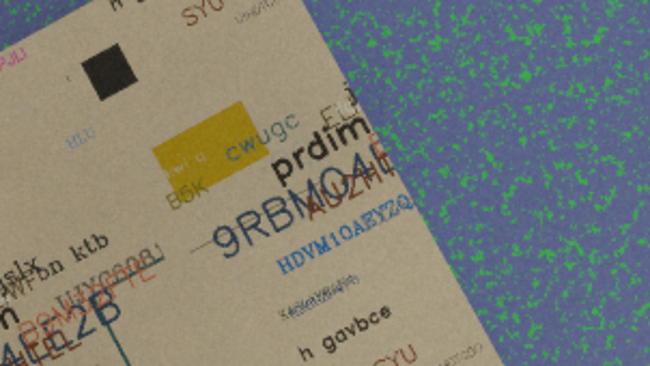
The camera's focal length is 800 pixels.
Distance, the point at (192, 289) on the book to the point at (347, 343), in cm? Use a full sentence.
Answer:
Measured point to point, the point at (192, 289) on the book and the point at (347, 343) are 4.8 centimeters apart.
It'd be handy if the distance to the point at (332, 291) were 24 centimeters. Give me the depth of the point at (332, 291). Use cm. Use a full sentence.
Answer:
The z-distance from the camera to the point at (332, 291) is 23.9 centimeters.
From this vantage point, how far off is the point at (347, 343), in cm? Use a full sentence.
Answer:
The camera sees the point at (347, 343) at a depth of 23.9 centimeters.
